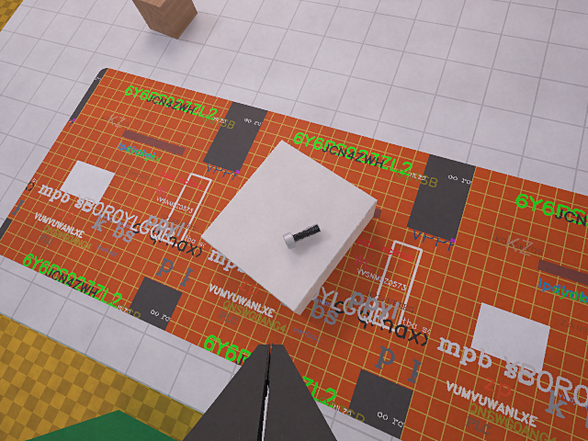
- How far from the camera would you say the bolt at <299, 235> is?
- Around 10.6in.
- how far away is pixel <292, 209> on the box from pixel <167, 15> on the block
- Around 11.1in.
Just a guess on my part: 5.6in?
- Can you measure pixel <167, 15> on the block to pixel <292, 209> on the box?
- Around 11.1in.
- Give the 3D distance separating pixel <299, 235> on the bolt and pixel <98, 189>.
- Around 9.3in.
